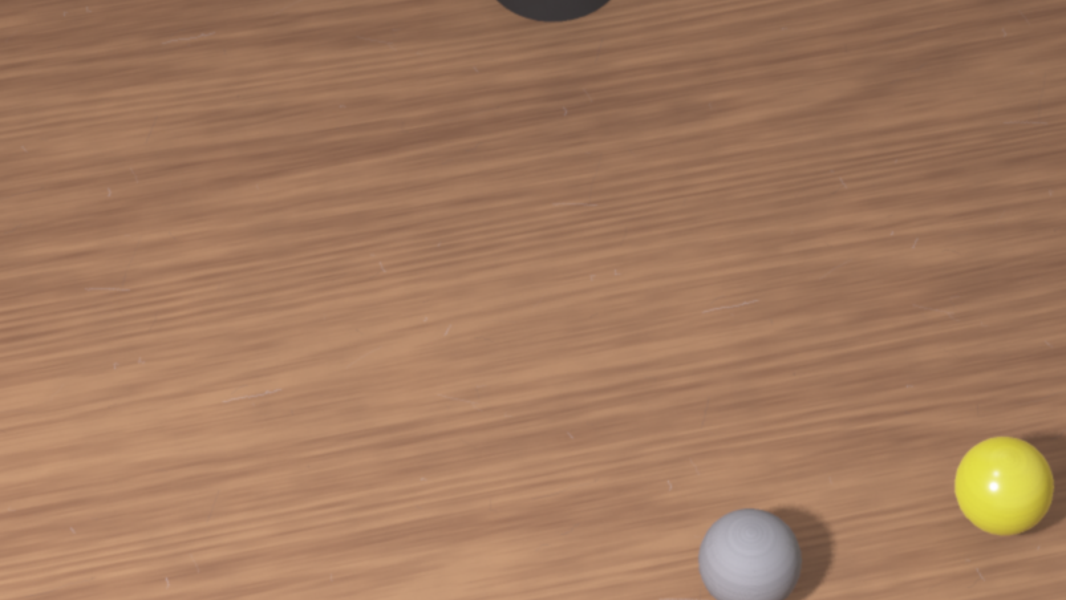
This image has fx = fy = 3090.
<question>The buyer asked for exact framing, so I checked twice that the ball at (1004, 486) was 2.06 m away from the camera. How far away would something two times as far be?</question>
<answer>Going by the figure you gave, it's 4.12 m.</answer>
